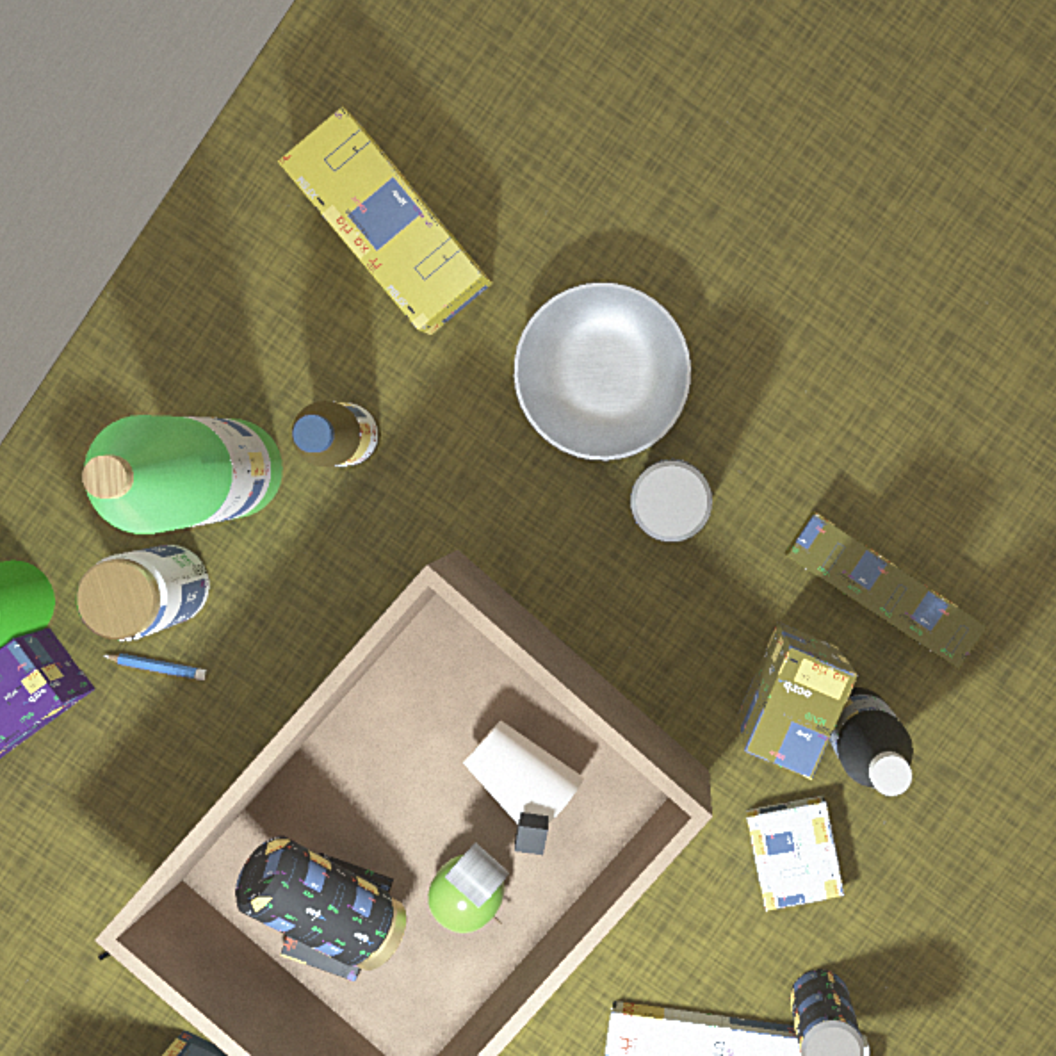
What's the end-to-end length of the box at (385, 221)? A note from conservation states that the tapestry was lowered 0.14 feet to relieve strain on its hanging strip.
0.6 feet
